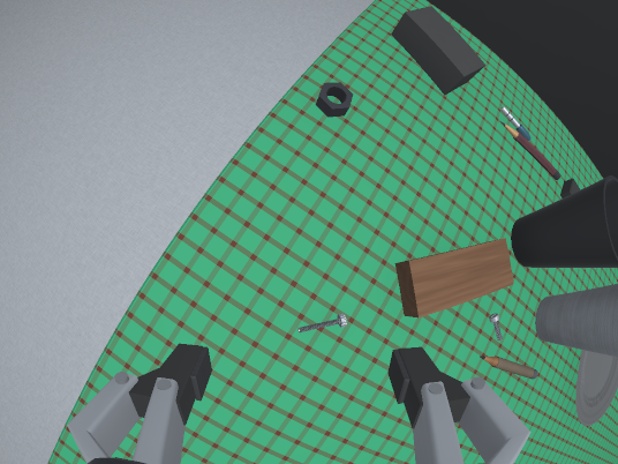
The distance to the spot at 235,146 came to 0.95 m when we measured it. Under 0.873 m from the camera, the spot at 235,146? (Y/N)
N
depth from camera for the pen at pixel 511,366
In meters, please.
approx. 0.194 m
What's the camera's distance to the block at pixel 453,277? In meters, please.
approx. 0.183 m
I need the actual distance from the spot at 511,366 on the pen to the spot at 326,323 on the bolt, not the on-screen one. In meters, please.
approx. 0.156 m
